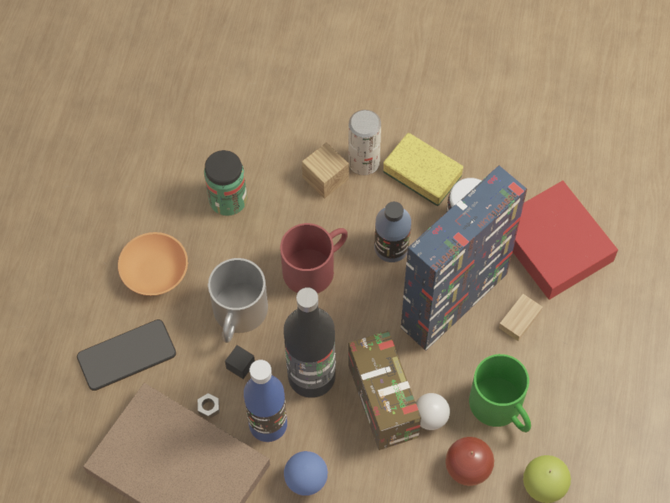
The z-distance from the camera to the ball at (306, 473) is 2.16 m.
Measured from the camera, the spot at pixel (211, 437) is 2.22 m away.
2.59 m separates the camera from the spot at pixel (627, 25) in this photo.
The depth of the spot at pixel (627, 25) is 2.59 m.
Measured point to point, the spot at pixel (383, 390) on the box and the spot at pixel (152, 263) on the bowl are 0.46 m apart.
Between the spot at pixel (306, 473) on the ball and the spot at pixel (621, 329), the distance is 0.57 m.
